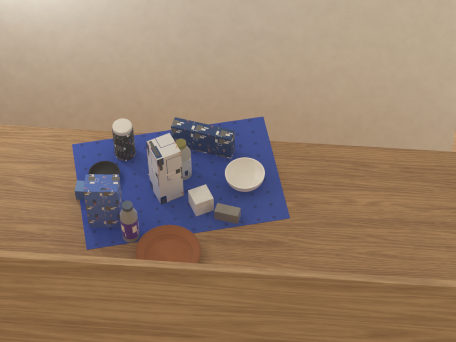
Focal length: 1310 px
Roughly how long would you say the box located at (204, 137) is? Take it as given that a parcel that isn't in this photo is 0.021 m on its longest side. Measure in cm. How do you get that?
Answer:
Distance from the camera ≈ 381.8 cm
Endpoints: (171, 131), (234, 144)
Size in pixels = √((234 - 171)² + (144 - 131)²) = 64 px
True size = distance from the camera · size in pixels / focal length = 381.8 · 64 / 1310 = 18.7 cm
